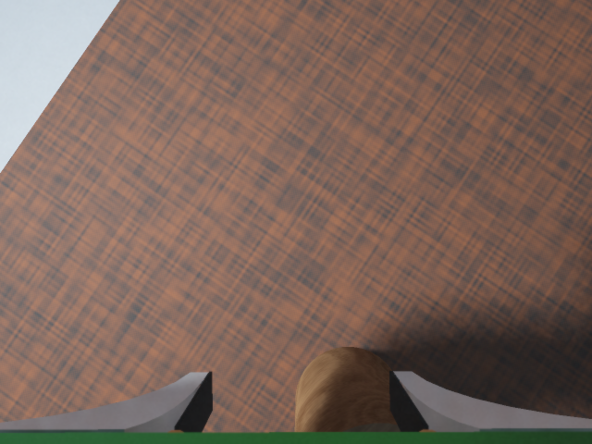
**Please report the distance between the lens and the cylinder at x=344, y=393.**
I'd estimate 13 centimeters.

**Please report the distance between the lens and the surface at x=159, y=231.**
It's 18.3 centimeters away.

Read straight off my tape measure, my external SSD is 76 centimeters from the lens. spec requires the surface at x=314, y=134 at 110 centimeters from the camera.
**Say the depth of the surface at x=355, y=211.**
Depth: 18.3 centimeters.

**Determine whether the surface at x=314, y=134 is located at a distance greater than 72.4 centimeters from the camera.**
no

